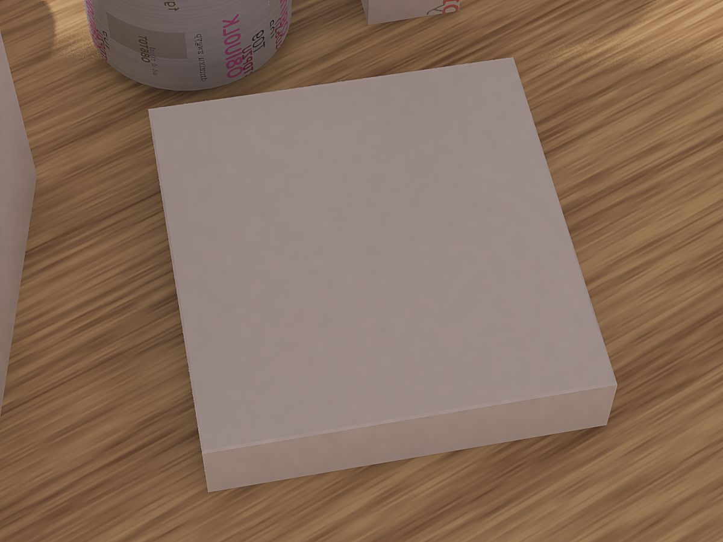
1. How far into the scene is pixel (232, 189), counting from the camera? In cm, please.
56.8
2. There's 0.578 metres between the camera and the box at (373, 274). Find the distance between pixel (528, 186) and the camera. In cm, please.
59.9
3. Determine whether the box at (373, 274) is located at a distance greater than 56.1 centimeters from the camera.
yes
